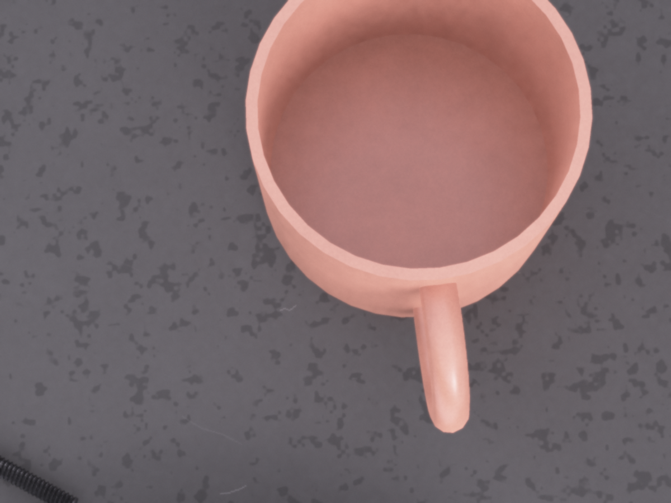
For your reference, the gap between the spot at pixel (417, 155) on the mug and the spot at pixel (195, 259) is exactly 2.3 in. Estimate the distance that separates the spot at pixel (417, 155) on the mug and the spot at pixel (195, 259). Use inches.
2.3 in.
